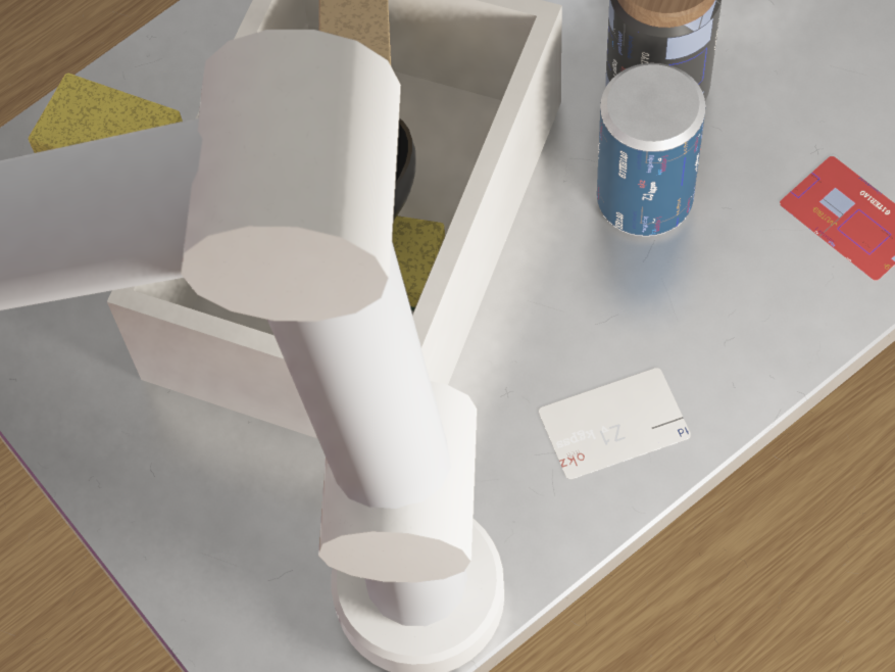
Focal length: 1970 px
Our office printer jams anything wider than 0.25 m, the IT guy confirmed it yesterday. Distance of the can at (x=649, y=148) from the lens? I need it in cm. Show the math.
Real size ≈ 6.3 cm
Edges: (599, 147), (699, 152)
Size in the image = √((699 - 599)² + (152 - 147)²) = 100 px
Depth = focal length · real size / size in the image = 1970 · 6.3 / 100 = 124.1 cm
